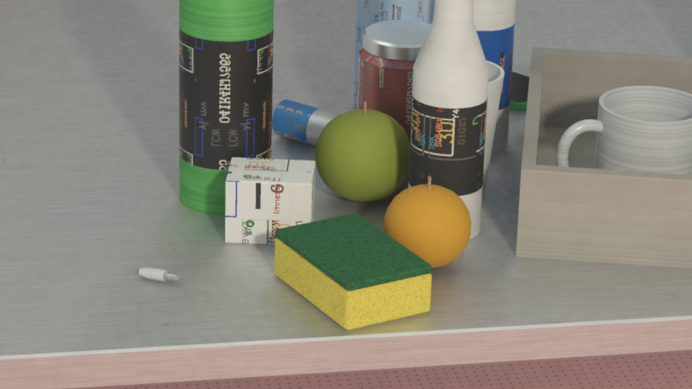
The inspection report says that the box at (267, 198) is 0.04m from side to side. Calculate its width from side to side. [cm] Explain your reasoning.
True size ~ 4.0 cm (from the question)
No estimate is needed, so the answer is 4.0 cm.
